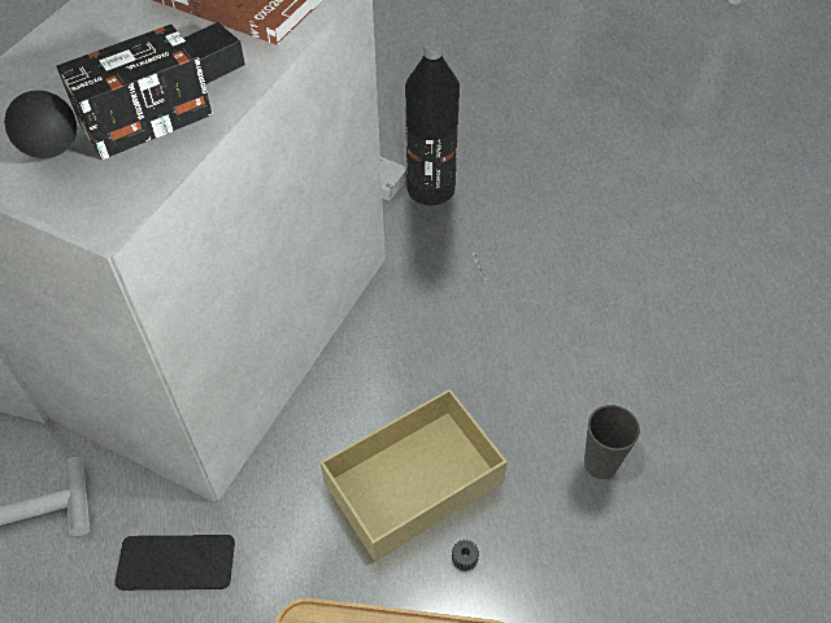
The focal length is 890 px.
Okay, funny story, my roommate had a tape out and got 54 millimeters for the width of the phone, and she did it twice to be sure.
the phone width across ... 54 millimeters
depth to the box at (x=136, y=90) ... 653 millimeters
